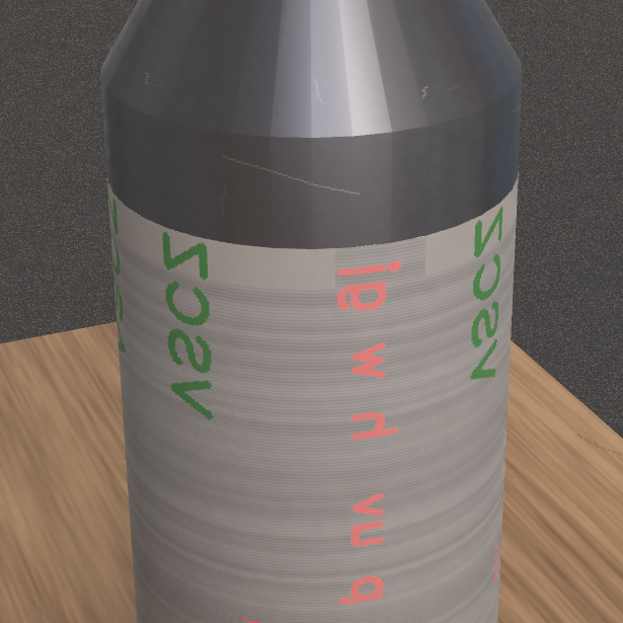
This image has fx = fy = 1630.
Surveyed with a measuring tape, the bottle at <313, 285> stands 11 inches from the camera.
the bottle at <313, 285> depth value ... 11 inches.
